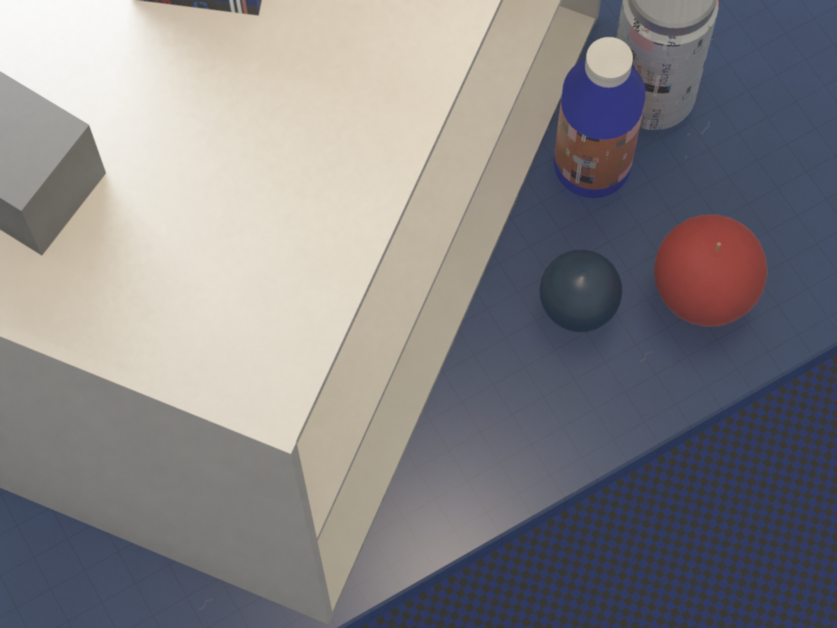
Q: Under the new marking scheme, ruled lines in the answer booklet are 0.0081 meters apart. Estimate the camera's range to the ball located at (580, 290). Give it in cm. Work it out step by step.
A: Real span ≈ 5.5 cm
Edges: (540, 290), (621, 290)
Span in pixels = 621 − 540 = 81 px
Focal length ≈ 2030 px
Distance from the camera = focal length × real span ÷ span in pixels = 2030 × 5.5 ÷ 81 = 137.8 cm
